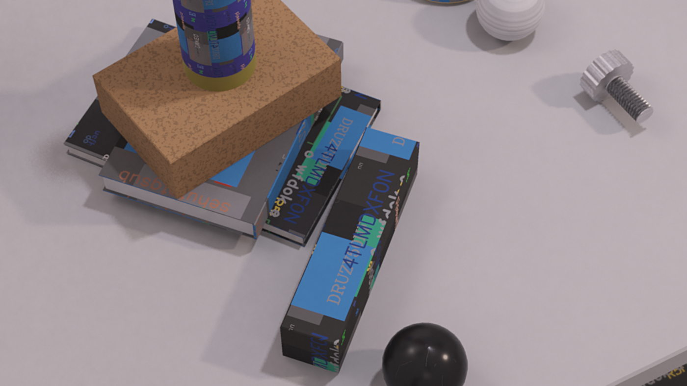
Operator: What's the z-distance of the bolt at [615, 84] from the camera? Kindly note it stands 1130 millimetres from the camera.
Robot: It's 1130 millimetres away.
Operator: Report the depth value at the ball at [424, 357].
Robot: The camera is 947 millimetres from the ball at [424, 357].
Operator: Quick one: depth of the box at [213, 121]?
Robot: 1034 millimetres from the camera.
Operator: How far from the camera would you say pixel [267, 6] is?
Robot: That's 1101 millimetres.
